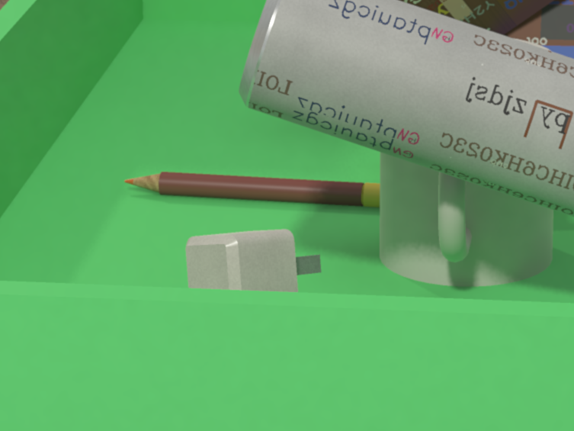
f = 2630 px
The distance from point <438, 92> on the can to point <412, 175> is 0.094 metres.
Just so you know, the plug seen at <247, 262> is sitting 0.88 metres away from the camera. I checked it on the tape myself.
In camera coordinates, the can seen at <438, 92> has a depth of 0.907 metres.
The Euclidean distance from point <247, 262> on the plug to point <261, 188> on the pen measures 0.215 metres.
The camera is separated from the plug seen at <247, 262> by 0.88 metres.
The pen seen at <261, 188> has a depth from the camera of 1.094 metres.
